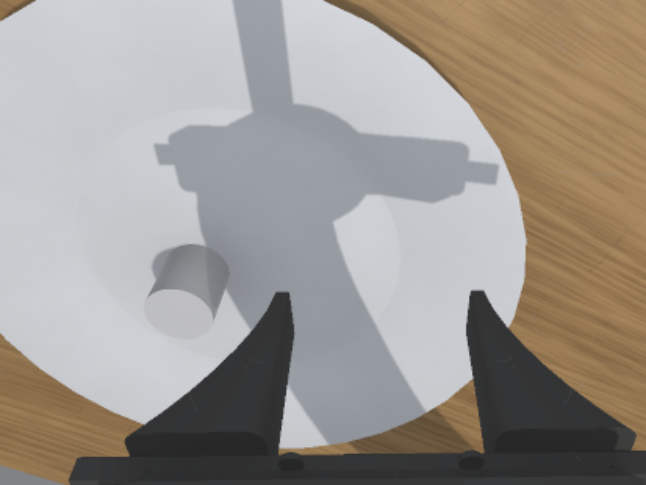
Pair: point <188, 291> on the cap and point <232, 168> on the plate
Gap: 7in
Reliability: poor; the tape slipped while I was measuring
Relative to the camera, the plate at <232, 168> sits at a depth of 10.3in.
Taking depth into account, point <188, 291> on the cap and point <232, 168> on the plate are 2.1in apart.
